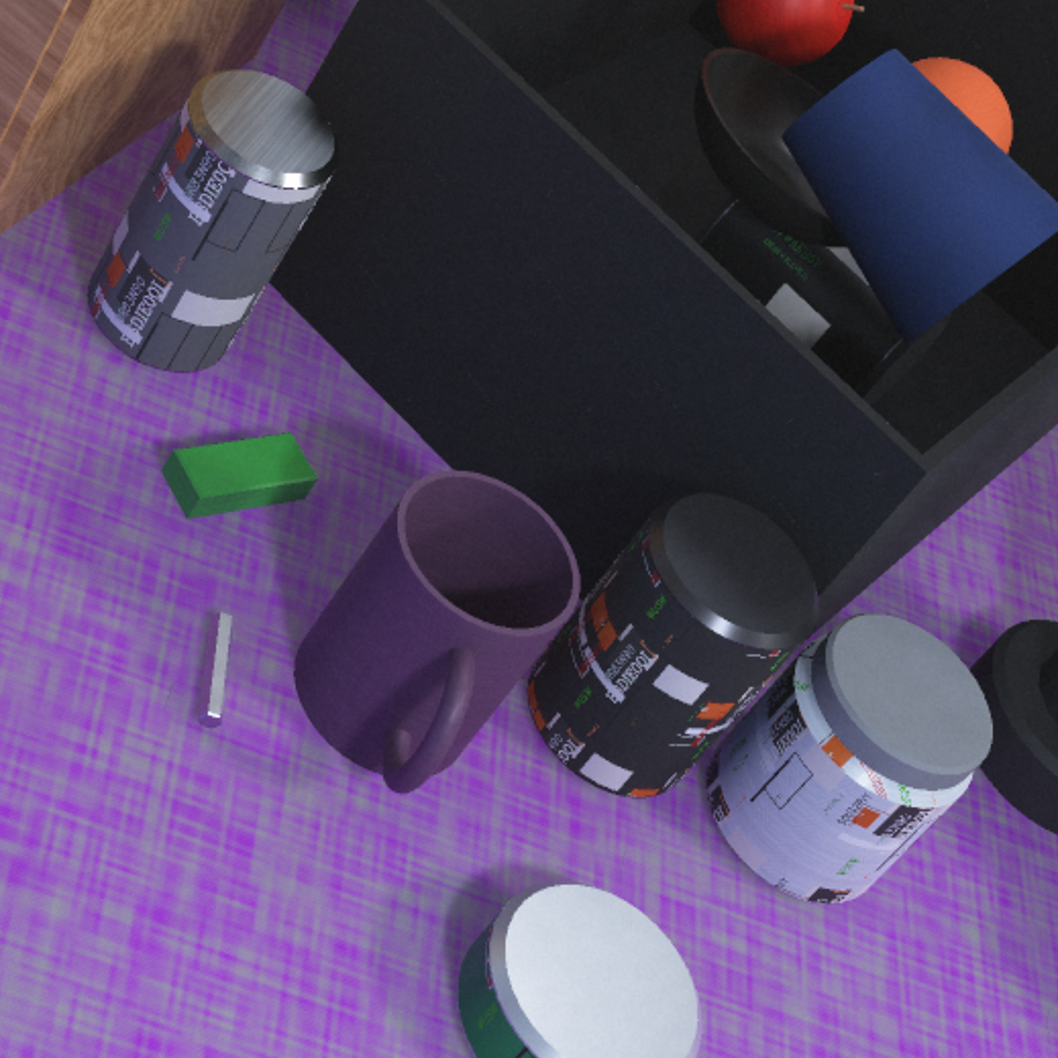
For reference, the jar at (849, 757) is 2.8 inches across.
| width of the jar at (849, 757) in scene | 2.8 inches |
